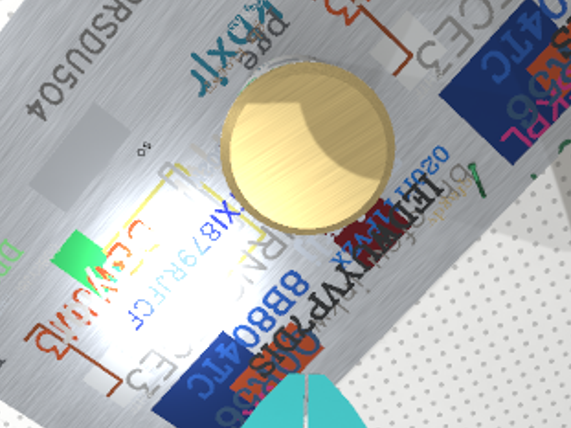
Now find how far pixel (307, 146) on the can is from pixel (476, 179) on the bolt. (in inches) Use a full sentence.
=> Measured point to point, pixel (476, 179) on the bolt and pixel (307, 146) on the can are 6.5in apart.
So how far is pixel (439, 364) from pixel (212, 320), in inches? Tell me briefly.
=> Going straight from pixel (439, 364) to pixel (212, 320) covers 5.9in.
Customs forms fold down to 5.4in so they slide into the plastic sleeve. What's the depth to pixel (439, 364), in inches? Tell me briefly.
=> Pixel (439, 364) is at a depth of 15.1in.
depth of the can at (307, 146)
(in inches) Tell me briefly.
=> The can at (307, 146) sits 8.5in from the camera.
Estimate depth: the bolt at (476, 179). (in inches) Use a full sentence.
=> Relative to the camera, the bolt at (476, 179) sits at a depth of 13.5in.
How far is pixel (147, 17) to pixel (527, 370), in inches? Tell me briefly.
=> Going straight from pixel (147, 17) to pixel (527, 370) covers 12.7in.
